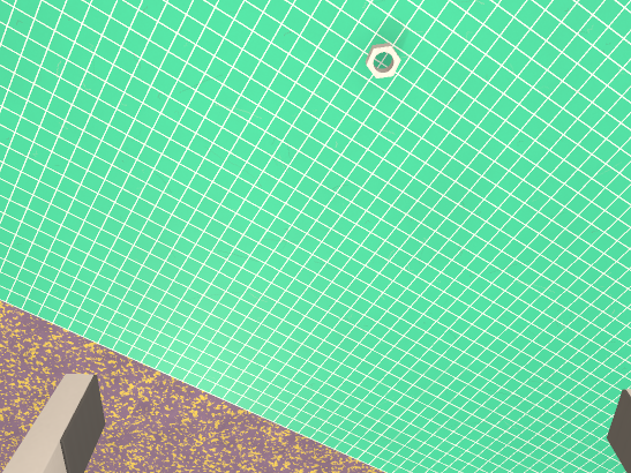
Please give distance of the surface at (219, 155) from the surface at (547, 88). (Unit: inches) 6 inches
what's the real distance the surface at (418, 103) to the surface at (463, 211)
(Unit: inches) 2.4 inches
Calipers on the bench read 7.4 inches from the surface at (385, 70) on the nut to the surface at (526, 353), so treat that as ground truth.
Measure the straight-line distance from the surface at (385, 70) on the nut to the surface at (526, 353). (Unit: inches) 7.4 inches
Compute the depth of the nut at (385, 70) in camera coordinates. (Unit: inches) 10.1 inches
